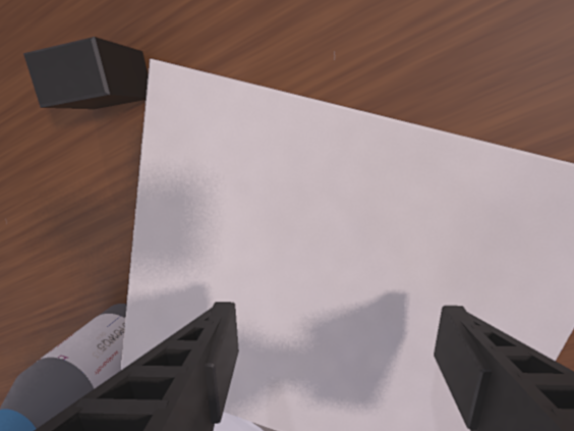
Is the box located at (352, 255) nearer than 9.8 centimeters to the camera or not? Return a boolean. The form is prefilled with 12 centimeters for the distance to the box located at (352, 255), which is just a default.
False
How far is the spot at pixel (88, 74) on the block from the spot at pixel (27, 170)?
About 12.3 centimeters
